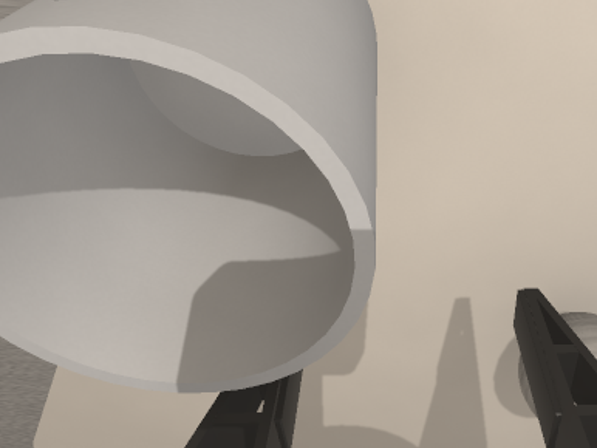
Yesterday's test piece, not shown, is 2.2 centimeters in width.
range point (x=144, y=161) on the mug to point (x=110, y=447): 19.4 centimeters
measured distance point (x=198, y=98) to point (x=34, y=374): 16 centimeters
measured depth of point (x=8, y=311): 9.7 centimeters
